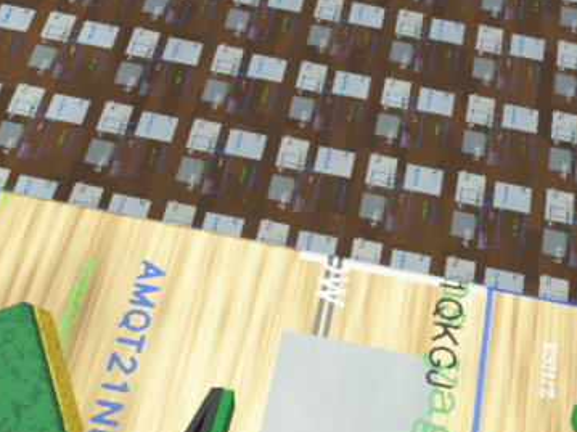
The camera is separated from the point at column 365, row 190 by 1.297 m.
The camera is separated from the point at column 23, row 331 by 0.299 m.
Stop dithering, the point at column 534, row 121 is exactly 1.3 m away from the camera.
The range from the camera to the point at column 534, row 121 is 1.3 m.
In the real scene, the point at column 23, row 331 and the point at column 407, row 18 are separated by 1.287 m, point to point.
